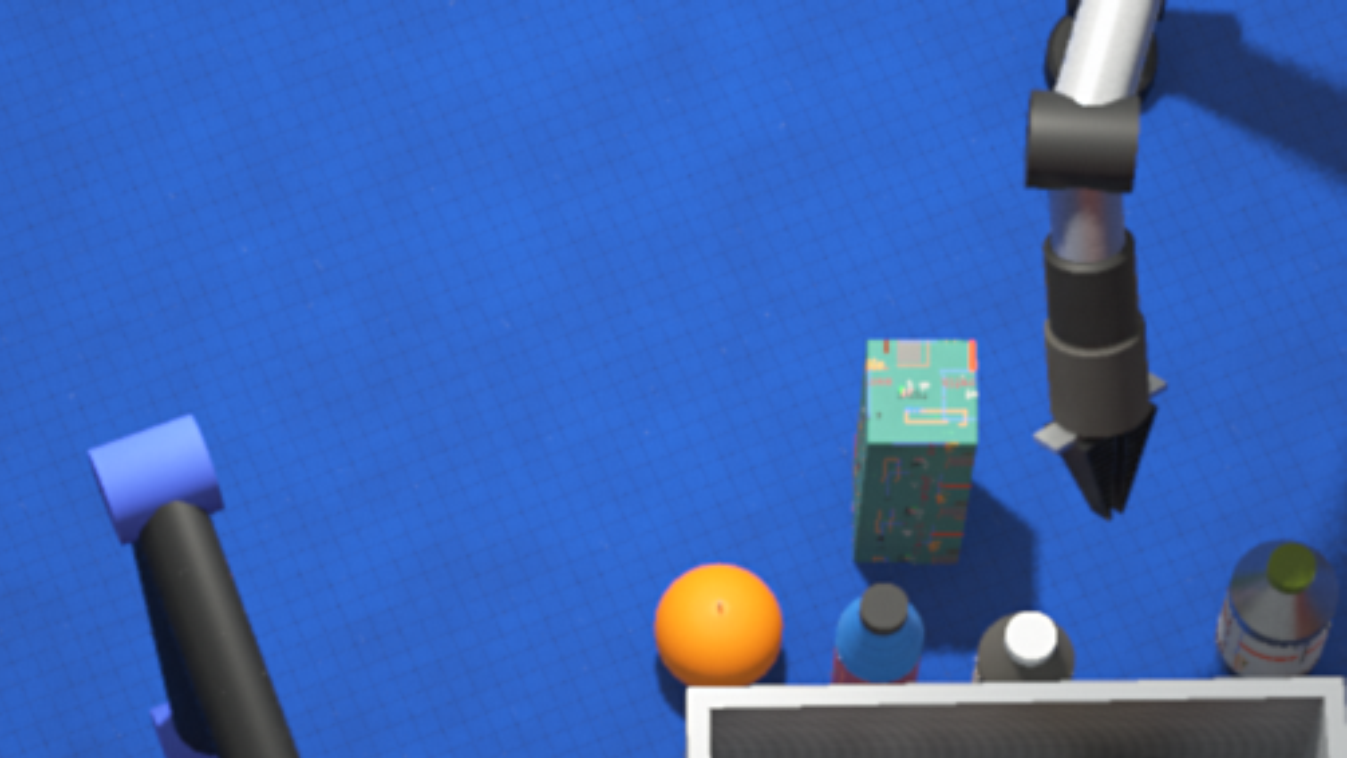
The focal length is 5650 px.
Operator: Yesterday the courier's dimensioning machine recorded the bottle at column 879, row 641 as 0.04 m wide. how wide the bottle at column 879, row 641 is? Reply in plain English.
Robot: It's 0.04 m, as stated.
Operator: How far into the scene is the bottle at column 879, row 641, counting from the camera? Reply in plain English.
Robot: That's 2.63 m.
